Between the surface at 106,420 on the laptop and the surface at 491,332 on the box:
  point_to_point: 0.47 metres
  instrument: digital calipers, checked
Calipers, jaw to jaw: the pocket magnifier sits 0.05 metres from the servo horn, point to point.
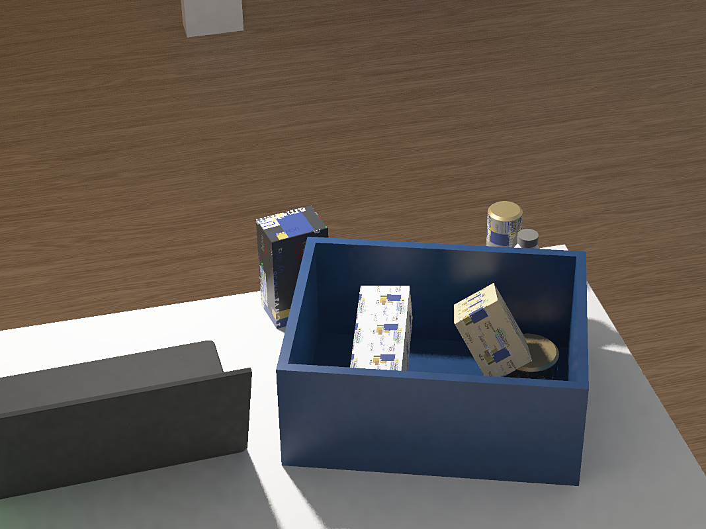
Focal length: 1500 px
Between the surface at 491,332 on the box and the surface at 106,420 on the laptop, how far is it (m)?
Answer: 0.47 metres
